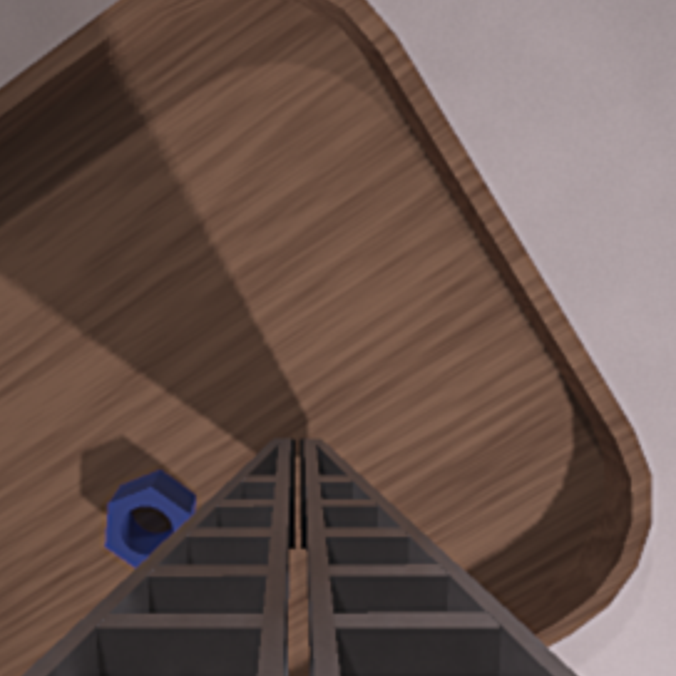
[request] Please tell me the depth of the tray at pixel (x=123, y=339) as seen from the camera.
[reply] About 14.9 centimetres
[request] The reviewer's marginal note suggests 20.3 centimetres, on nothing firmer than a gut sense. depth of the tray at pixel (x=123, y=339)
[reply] About 14.9 centimetres
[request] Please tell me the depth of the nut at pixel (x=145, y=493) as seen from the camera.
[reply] About 14.7 centimetres
